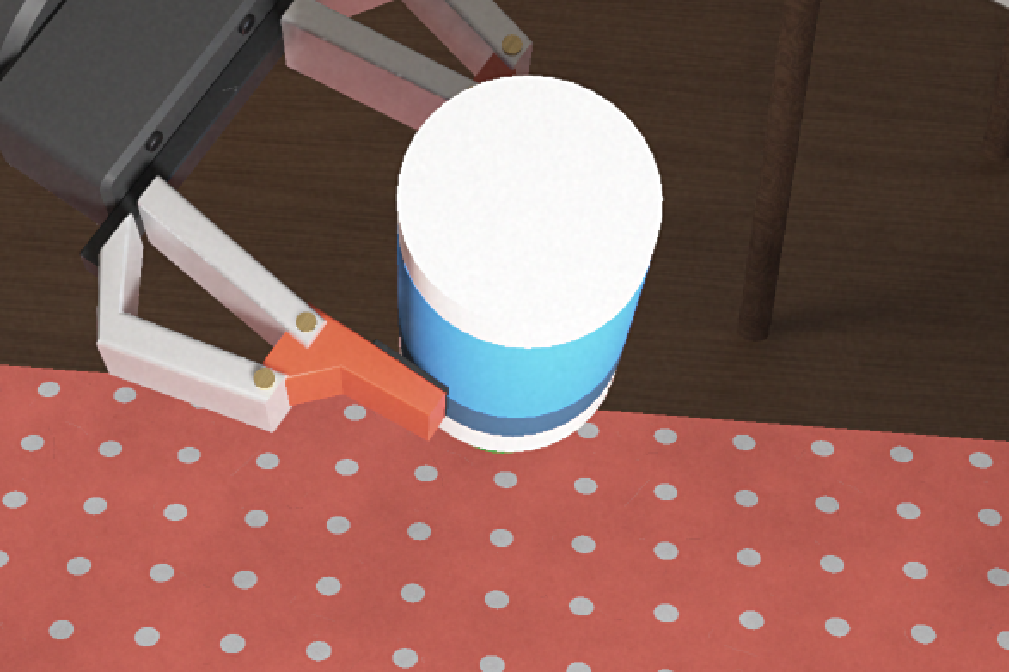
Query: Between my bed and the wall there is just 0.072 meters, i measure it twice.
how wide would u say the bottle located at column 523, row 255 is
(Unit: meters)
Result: roughly 0.048 meters
